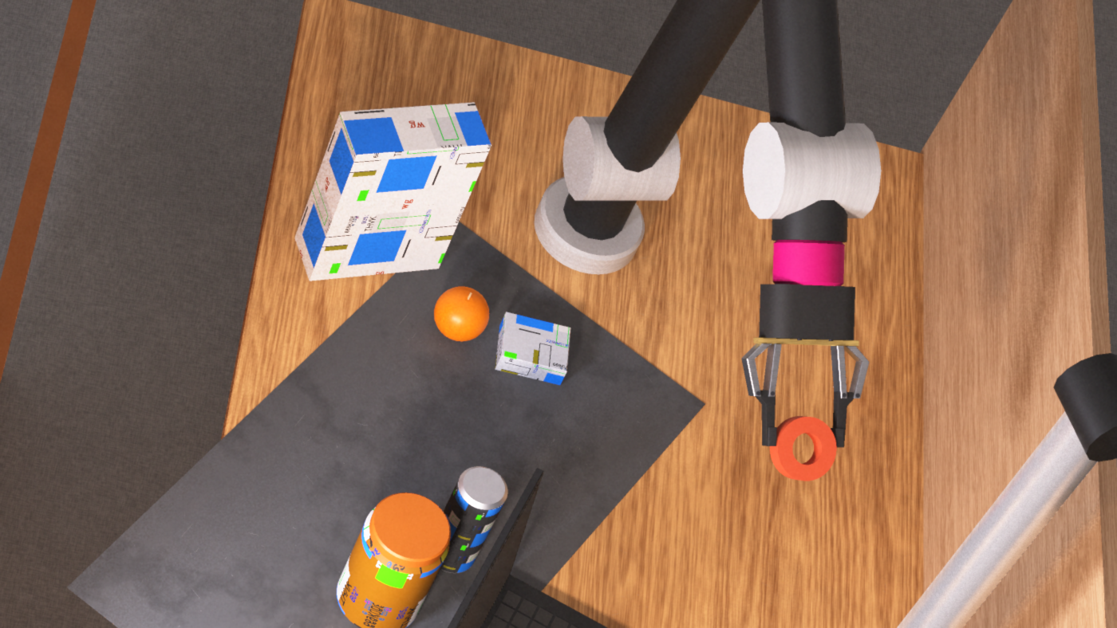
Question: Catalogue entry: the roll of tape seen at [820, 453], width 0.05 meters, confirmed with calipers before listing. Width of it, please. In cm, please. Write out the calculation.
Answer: True size: about 5.0 cm (your figure)
There's nothing to calculate: the width is 5.0 cm.
